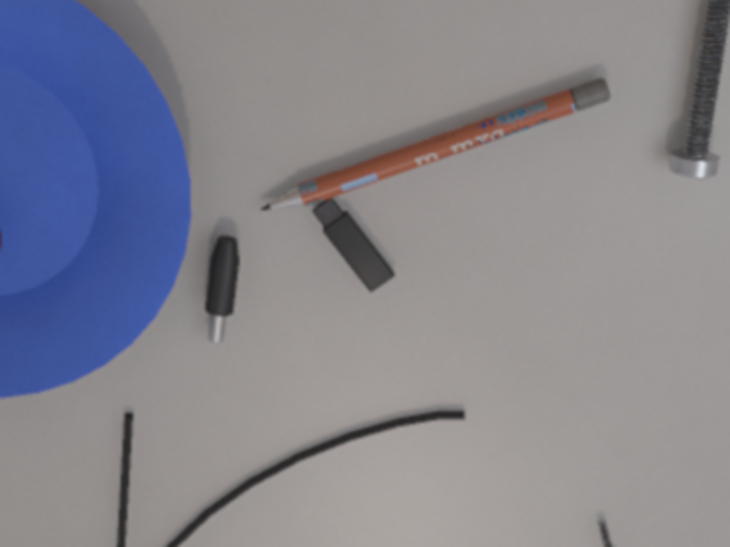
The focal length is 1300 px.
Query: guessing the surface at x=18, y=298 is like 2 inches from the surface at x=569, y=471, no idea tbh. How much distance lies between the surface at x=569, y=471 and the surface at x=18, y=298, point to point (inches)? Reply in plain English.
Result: Estimated: 7.9 inches.
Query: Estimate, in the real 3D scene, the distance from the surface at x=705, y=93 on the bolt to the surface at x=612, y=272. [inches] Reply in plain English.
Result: It's about 2.6 inches.
